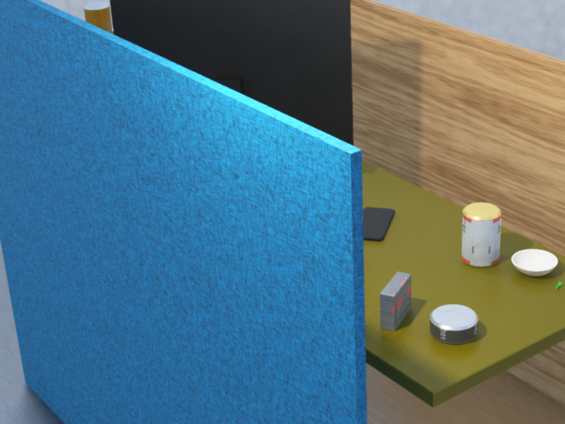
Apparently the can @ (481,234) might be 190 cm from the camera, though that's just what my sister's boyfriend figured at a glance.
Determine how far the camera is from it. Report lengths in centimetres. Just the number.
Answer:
225
